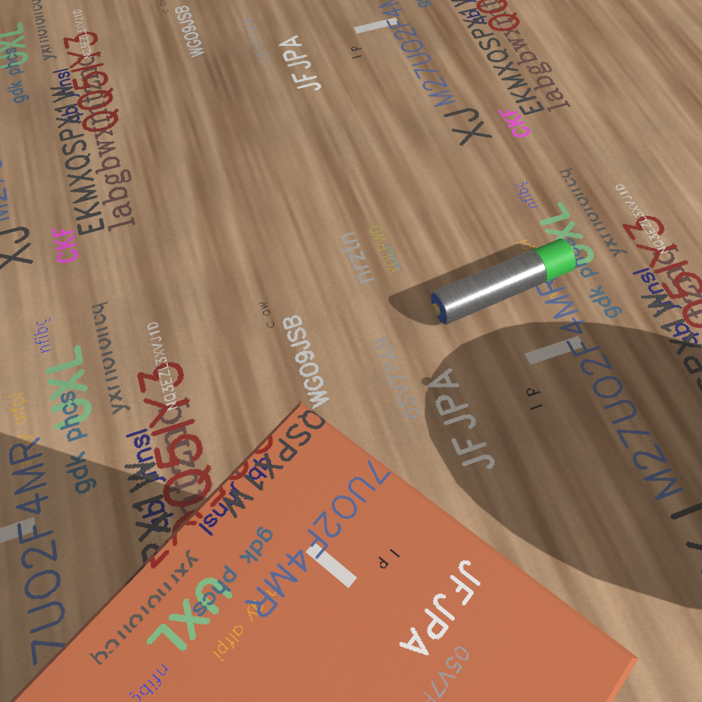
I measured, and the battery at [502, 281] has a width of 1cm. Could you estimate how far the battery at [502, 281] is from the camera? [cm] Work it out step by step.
Actual size ≈ 1.0 cm, as given
Opposite edges: (496, 265), (510, 297)
Size in pixels = sqrt((510 - 496)^2 + (297 - 265)^2) = 35 px
Focal length ≈ 750 px
Depth = focal length * actual size / size in pixels = 750 * 1.0 / 35 = 21.4 cm
